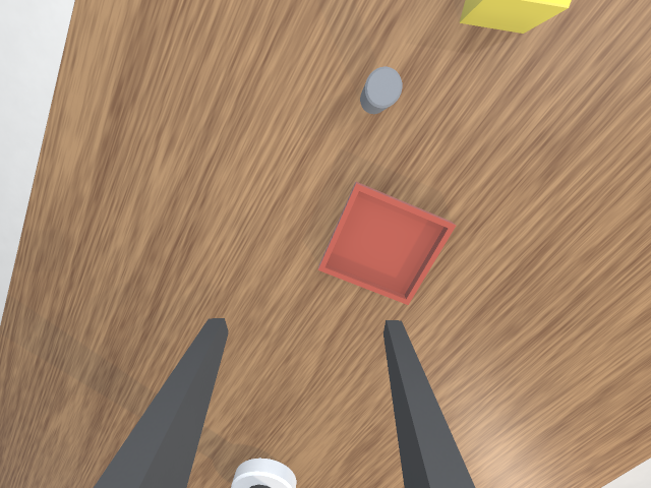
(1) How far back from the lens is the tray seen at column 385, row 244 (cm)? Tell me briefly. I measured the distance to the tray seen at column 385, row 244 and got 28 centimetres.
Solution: It's 28 cm away.
